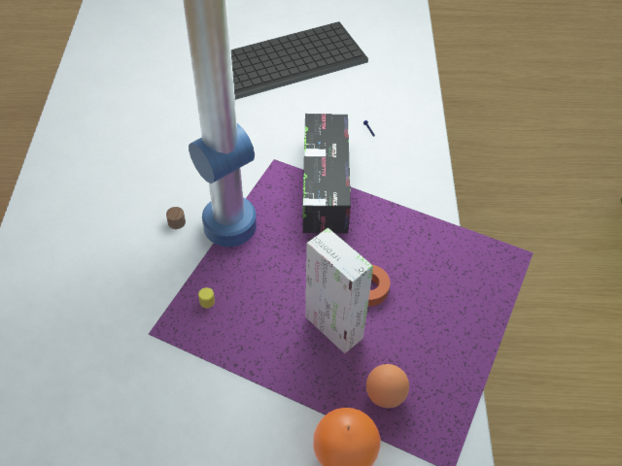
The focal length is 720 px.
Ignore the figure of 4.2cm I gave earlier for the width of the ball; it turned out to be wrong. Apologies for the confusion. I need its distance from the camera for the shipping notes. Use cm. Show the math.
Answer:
Physical size ≈ 5.4 cm
Endpoints: (366, 385), (408, 385)
Size in the image = 408 − 366 = 42 px
Depth = focal length × physical size / size in the image = 720 × 5.4 / 42 = 92.6 cm
